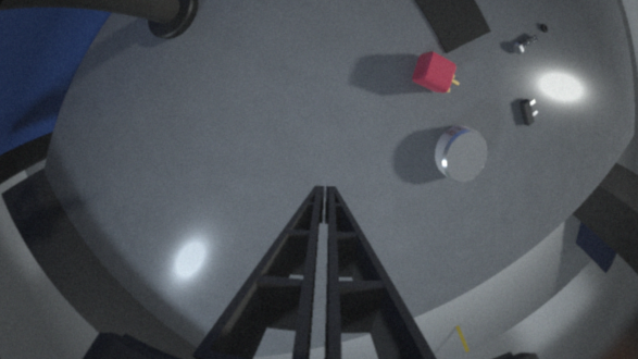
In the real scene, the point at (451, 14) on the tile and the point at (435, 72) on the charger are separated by 119 millimeters, point to point.
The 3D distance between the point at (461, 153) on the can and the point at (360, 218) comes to 190 millimeters.
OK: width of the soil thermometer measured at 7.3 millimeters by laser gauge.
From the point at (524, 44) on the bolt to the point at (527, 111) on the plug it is 120 millimeters.
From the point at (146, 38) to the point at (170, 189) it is 275 millimeters.
